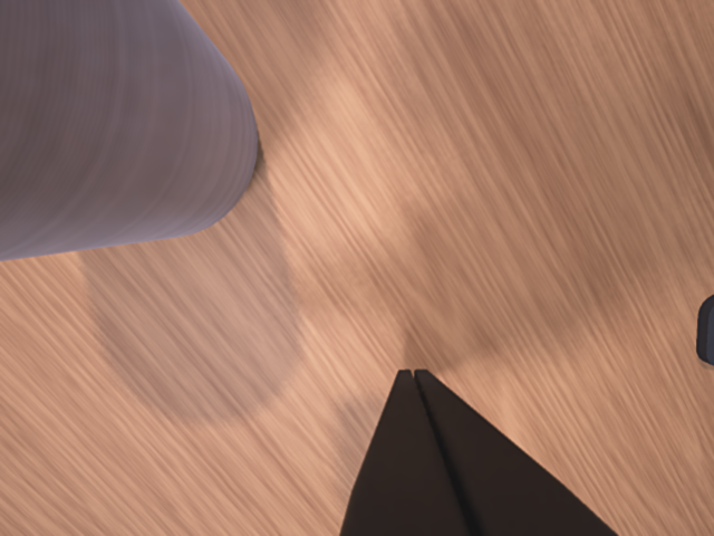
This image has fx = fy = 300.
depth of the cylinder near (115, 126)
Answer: Approx. 1.5 in.
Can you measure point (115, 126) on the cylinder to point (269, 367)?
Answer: Approx. 3.2 in.
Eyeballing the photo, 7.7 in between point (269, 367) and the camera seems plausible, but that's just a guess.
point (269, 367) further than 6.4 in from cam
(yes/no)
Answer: No.
